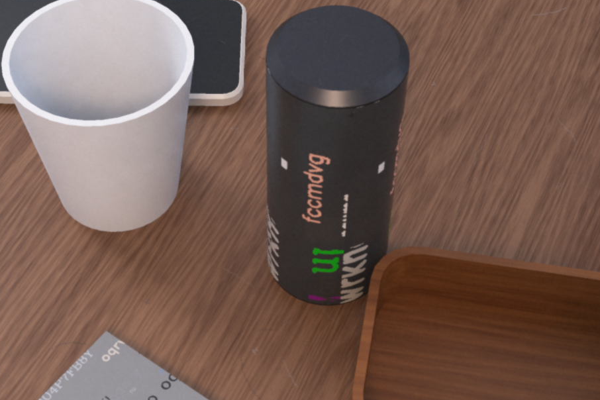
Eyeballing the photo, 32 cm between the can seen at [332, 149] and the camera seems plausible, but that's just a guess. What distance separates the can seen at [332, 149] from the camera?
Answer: 44 cm
